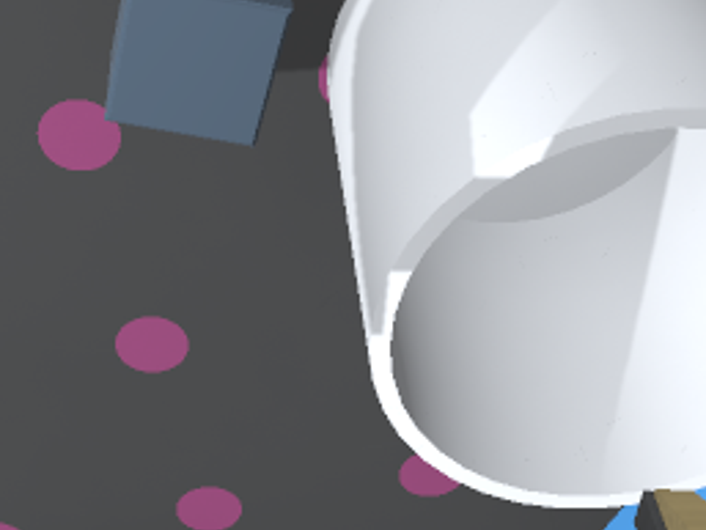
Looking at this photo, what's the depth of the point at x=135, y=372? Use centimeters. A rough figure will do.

30

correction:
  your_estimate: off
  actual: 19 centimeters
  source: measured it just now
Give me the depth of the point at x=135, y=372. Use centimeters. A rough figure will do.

19

